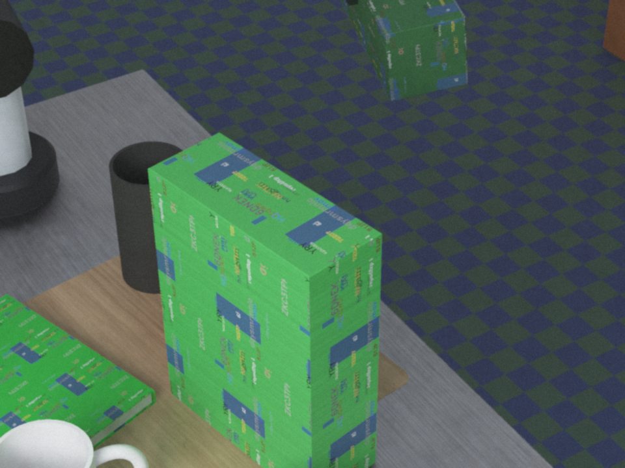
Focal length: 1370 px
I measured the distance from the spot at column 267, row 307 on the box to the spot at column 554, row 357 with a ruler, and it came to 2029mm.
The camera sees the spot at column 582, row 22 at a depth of 4308mm.
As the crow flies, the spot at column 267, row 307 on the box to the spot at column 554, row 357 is 2029mm.
